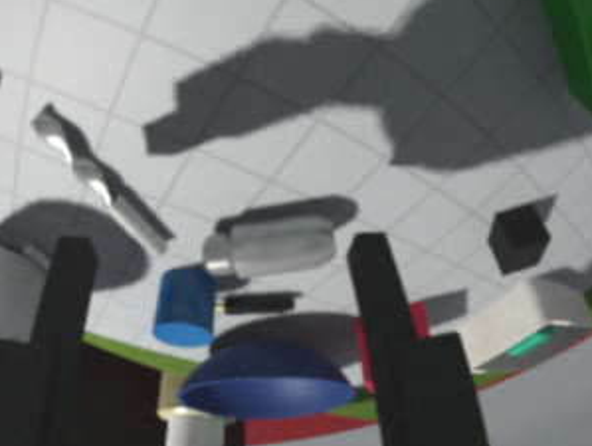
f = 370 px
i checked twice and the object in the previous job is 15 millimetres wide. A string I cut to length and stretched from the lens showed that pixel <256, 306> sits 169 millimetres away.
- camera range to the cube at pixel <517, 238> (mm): 136
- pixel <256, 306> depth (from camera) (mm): 169
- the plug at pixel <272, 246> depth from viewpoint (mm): 121
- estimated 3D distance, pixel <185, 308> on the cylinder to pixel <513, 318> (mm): 185
